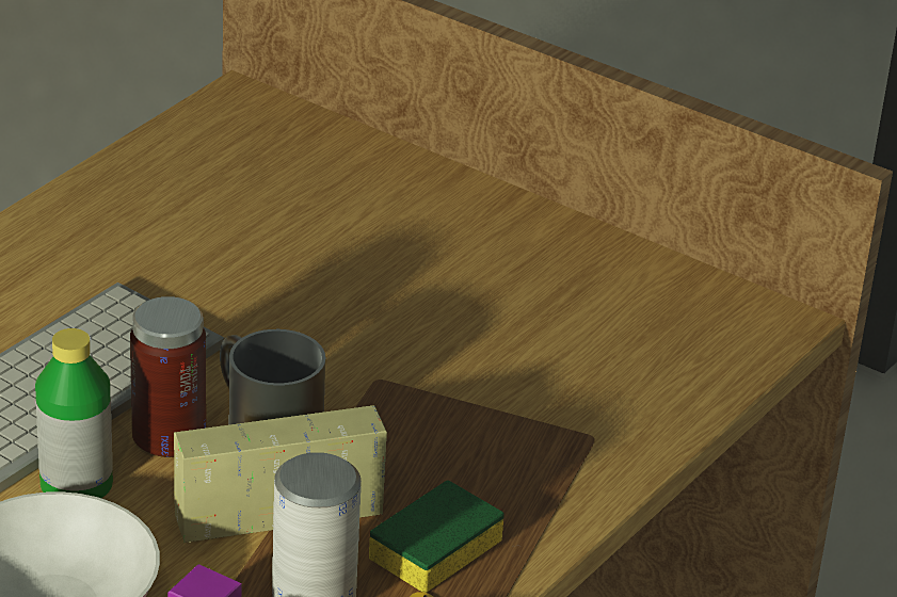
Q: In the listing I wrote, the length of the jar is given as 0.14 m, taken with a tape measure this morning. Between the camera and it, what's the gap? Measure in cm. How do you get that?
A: Actual size = 14.0 cm, as given
Opposite edges: (167, 296), (167, 456)
Size in pixels = 456 - 296 = 160 px
Focal length: about 2690 px
Depth = focal length * actual size / size in pixels = 2690 * 14.0 / 160 = 235.4 cm
